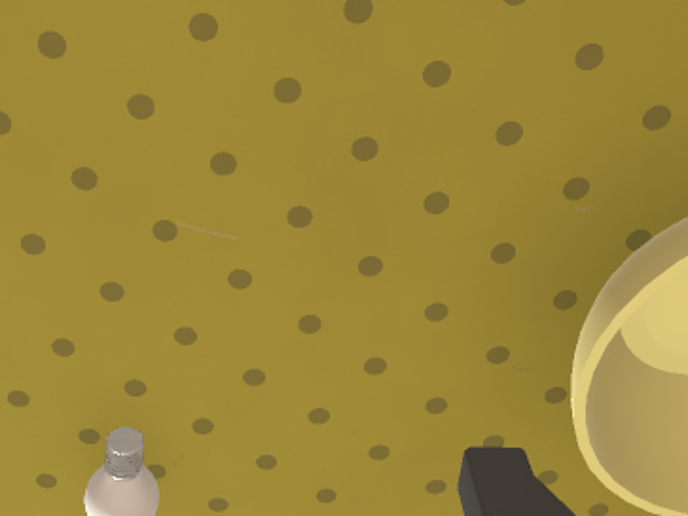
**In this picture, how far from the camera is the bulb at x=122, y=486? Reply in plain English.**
25.5 cm or so.

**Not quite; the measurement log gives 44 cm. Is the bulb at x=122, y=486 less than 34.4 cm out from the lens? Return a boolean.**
false

